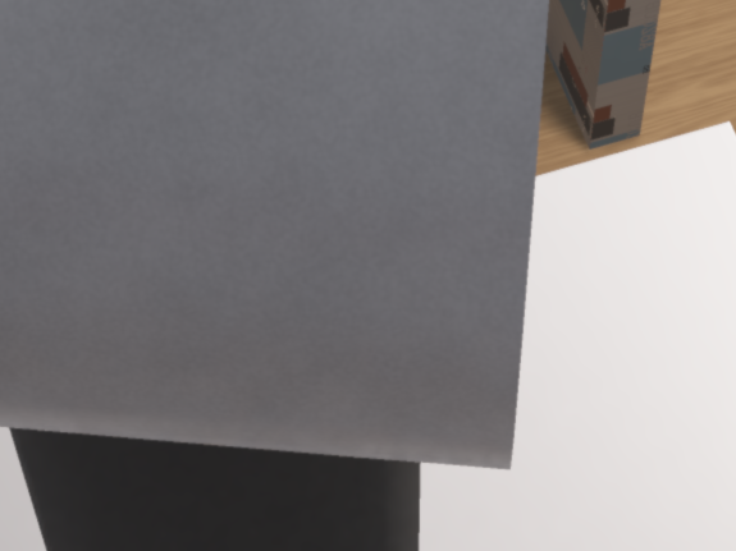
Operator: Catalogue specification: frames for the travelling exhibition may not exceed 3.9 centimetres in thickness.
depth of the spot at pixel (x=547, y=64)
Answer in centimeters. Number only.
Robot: 217.4
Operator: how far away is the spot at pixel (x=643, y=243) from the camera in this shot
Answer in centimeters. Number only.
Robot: 100.9
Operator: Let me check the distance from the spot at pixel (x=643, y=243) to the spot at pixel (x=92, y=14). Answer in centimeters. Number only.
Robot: 73.2
